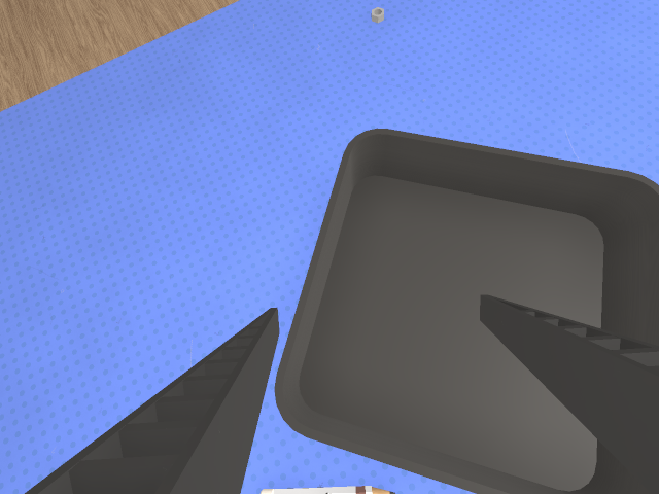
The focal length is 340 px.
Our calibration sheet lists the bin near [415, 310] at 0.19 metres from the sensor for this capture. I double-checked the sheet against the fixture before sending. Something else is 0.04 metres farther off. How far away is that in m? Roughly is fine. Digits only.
0.23
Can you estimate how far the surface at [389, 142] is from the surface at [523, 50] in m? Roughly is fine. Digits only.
0.15
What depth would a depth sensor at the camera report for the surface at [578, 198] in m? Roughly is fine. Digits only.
0.19
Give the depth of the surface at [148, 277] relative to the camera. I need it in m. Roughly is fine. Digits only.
0.21
